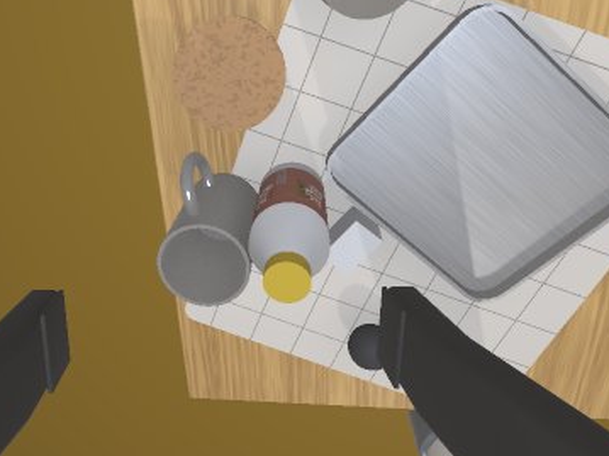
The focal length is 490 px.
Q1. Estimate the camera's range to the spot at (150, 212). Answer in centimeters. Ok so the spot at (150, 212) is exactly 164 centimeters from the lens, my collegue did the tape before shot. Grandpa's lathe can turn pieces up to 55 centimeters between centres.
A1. 164

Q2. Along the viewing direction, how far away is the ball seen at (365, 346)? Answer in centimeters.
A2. 57

